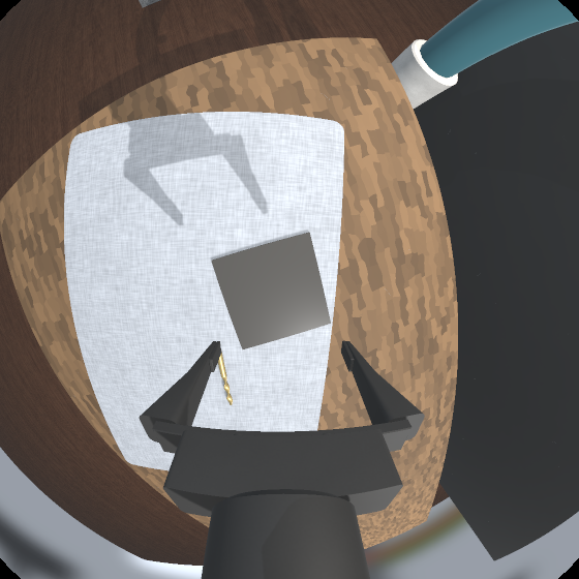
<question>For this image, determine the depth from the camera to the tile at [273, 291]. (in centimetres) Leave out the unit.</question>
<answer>26.9</answer>
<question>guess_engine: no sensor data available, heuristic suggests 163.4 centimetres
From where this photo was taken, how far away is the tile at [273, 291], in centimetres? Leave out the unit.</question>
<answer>26.9</answer>
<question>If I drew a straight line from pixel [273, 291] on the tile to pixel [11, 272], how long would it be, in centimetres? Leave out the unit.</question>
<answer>42.2</answer>
